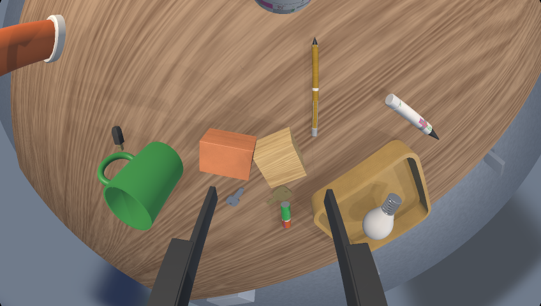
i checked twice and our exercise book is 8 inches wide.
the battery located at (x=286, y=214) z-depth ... 11 inches
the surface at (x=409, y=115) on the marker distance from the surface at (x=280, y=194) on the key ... 8 inches
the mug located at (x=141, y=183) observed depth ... 7 inches
